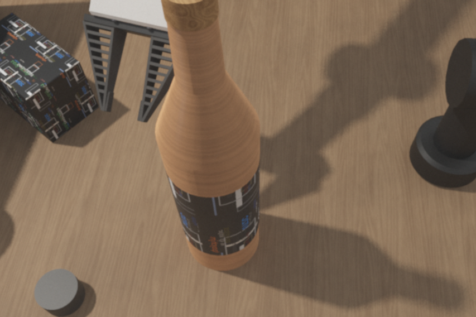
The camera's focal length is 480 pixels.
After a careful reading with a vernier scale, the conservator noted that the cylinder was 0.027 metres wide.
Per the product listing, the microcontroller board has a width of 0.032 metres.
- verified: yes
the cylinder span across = 0.027 metres
